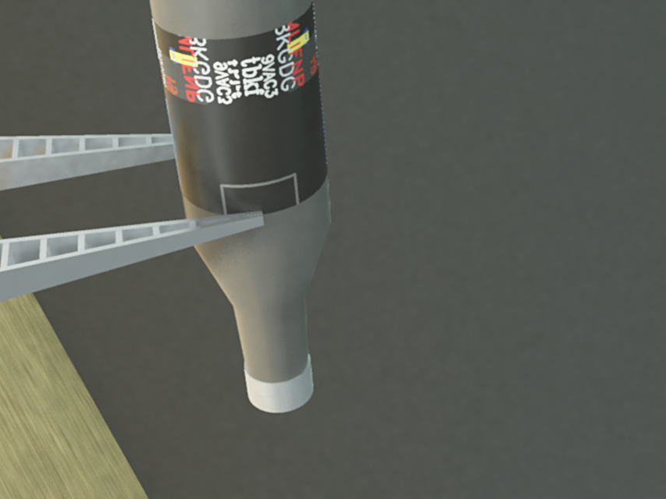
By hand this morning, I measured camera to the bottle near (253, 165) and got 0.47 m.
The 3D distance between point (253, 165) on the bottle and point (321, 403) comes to 1.117 m.
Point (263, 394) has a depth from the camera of 0.557 m.
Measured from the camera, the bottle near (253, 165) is 0.47 m away.
